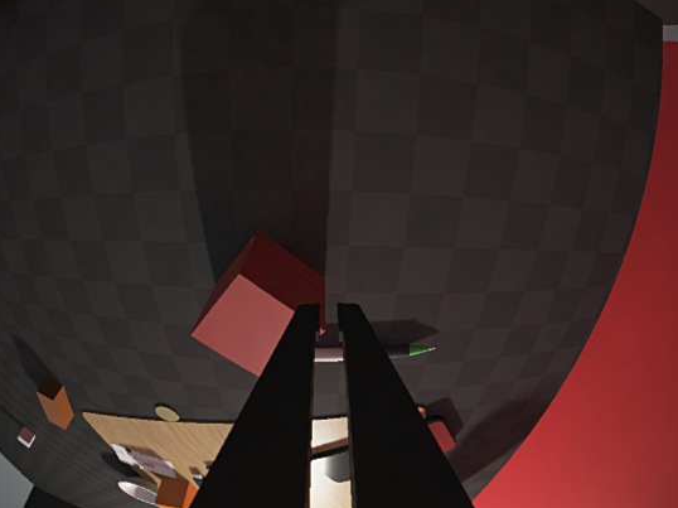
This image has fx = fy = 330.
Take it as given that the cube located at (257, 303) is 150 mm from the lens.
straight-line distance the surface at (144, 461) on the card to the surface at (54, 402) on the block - 145 mm
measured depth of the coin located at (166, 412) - 264 mm
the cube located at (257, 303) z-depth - 150 mm
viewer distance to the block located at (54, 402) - 239 mm
